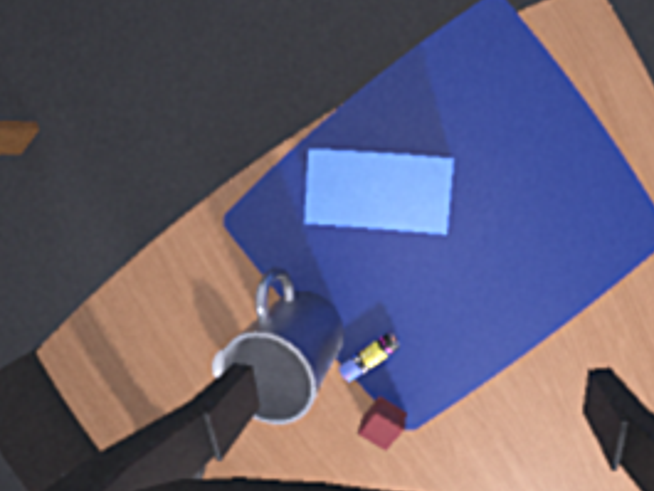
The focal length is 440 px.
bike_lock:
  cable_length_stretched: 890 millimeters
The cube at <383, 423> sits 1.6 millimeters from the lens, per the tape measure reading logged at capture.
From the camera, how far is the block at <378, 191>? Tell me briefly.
It's about 354 millimeters away.
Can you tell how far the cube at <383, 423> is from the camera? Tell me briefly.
I think there's been a mix-up: it looks like 409 millimeters, not 1.6 millimeters.
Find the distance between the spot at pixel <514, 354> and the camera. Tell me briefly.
Approximately 400 millimeters.
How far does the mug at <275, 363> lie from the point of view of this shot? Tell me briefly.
About 431 millimeters.
